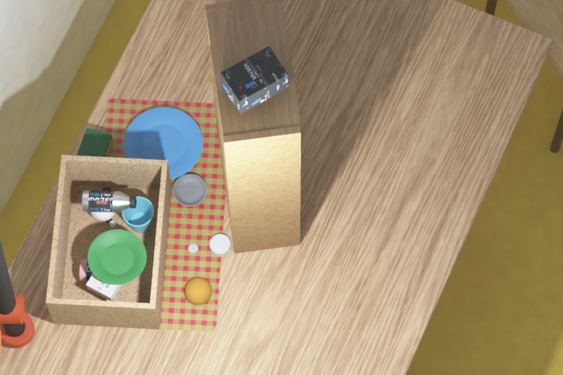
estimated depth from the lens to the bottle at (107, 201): 4.7 metres
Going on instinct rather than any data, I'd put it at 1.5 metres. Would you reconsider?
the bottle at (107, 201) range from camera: 4.7 metres
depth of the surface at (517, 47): 5 metres
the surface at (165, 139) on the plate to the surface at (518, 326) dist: 1.2 metres
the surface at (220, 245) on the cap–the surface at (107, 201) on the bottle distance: 0.3 metres
